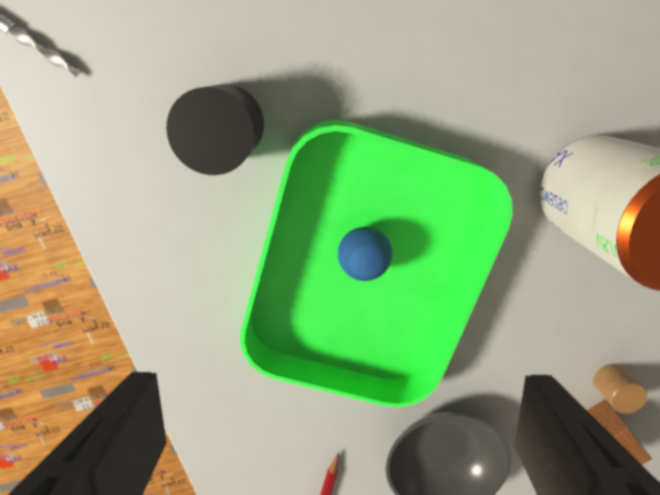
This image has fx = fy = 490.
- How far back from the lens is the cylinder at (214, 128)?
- 292 mm
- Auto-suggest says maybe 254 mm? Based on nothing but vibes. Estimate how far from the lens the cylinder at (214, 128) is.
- 292 mm
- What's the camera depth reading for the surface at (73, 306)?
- 1271 mm
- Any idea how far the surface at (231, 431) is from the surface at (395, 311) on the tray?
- 186 mm
